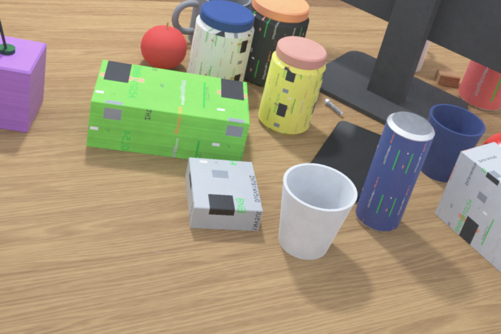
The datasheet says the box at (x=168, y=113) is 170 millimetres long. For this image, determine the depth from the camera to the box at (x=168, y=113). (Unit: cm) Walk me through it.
Actual span ≈ 17.0 cm (given)
Edges: (91, 102), (249, 123)
Span in pixels = √((249 - 91)² + (123 - 102)²) = 159 px
Focal length ≈ 720 px
Depth = focal length · actual span / span in pixels = 720 · 17.0 / 159 = 77.0 cm
